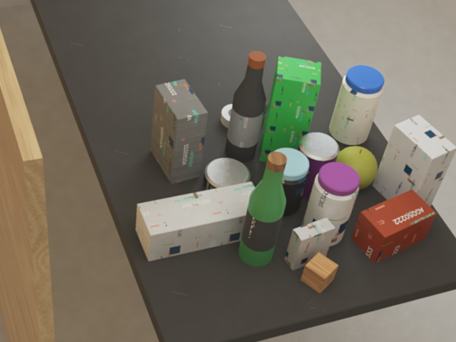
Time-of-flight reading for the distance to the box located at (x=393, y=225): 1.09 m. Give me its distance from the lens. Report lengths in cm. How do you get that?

Depth ≈ 109.0 cm, as given
No estimate is needed, so the answer is 109.0 cm.
